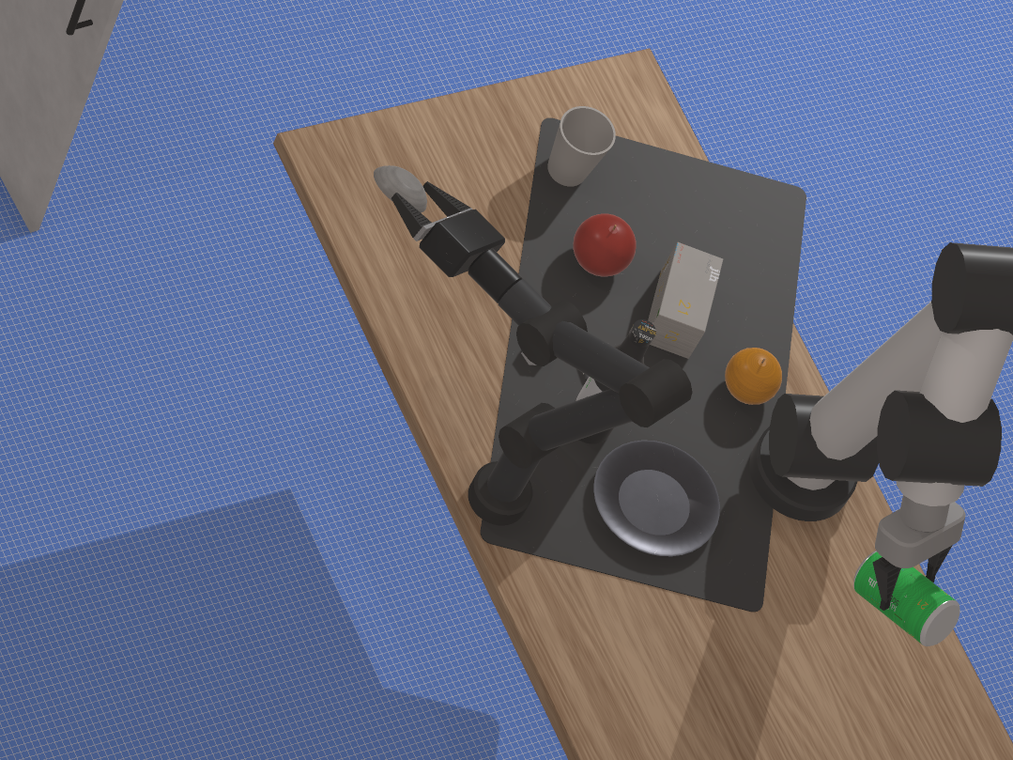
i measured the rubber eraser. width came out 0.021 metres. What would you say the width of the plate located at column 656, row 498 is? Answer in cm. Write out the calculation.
Depth ≈ 564.9 cm
Opposite edges: (610, 451), (703, 544)
Size in the image = √((703 − 610)² + (544 − 451)²) = 132 px
Focal length ≈ 4490 px
Physical size = depth × size in the image ÷ focal length = 564.9 × 132 ÷ 4490 = 16.6 cm
